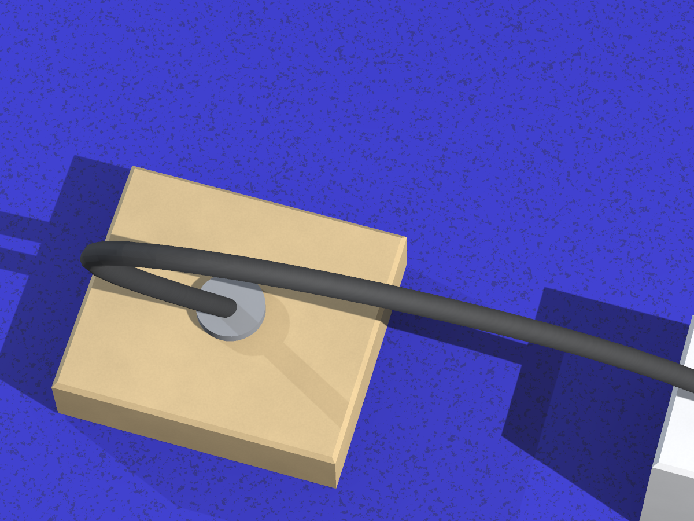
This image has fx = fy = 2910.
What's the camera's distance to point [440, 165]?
Approx. 1.29 meters
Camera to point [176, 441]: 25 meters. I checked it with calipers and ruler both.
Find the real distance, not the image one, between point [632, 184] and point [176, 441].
Approx. 0.23 meters
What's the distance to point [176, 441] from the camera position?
That 25 meters doesn't fit this picture. I'd estimate 1.23 meters.
